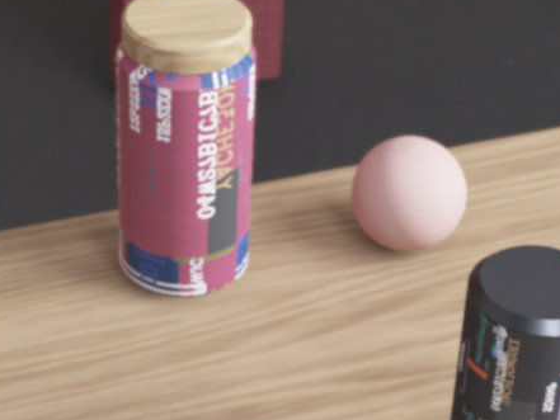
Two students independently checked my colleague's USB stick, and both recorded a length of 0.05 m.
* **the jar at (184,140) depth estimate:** 0.8 m
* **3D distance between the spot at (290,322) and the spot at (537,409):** 0.21 m
